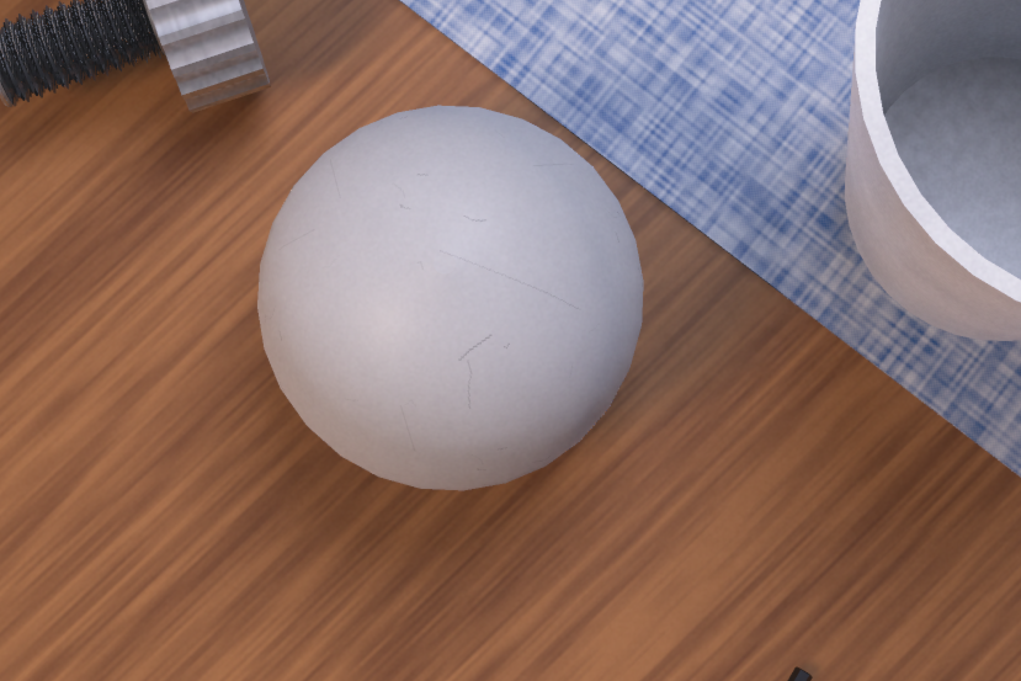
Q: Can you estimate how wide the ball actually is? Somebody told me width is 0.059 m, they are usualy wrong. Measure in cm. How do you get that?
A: Distance ≈ 37.4 cm
Endpoints: (282, 207), (618, 388)
Size in pixels = √((618 - 282)² + (388 - 207)²) = 382 px
Focal length ≈ 2230 px
Physical size = distance × size in pixels / focal length = 37.4 × 382 / 2230 = 6.4 cm
